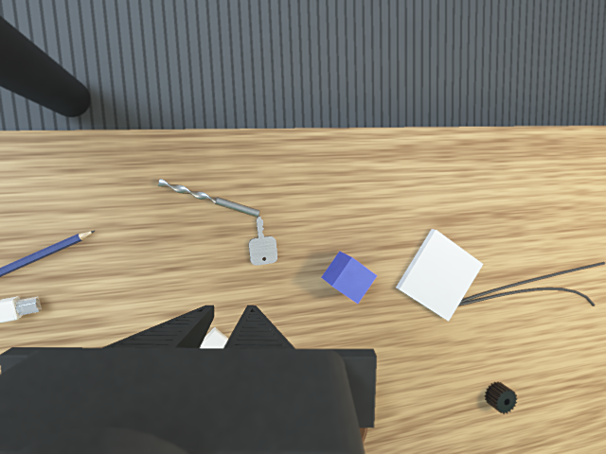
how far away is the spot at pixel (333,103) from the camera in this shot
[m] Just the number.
1.084
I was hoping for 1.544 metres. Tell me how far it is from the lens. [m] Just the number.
1.084
